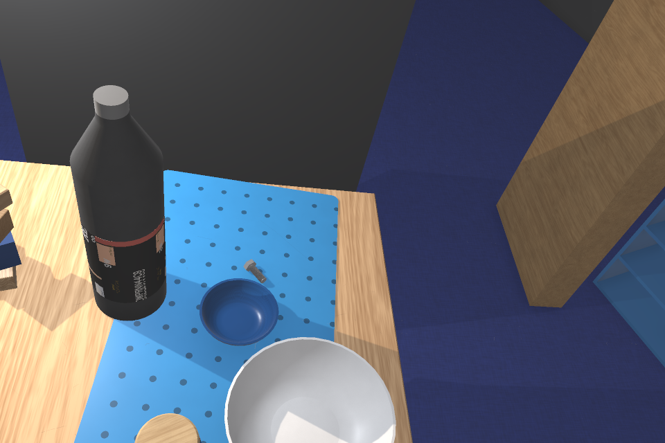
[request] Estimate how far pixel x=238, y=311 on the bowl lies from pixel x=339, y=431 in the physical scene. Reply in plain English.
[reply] Straight-line distance, pixel x=238, y=311 on the bowl to pixel x=339, y=431: 19.8 cm.
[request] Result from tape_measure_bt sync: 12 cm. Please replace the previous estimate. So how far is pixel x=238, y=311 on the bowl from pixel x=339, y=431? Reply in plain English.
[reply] A straight line from pixel x=238, y=311 on the bowl to pixel x=339, y=431 would be 12 cm long.
